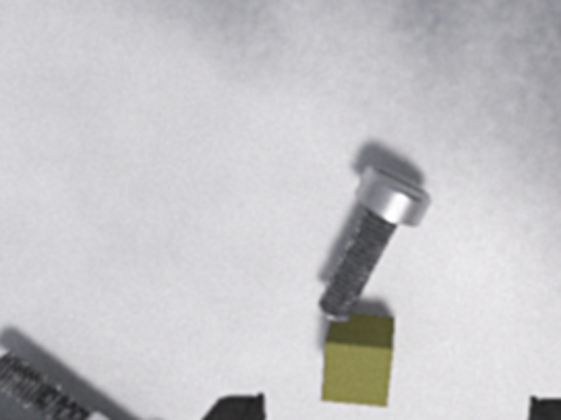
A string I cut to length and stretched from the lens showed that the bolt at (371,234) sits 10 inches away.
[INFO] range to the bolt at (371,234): 10 inches.
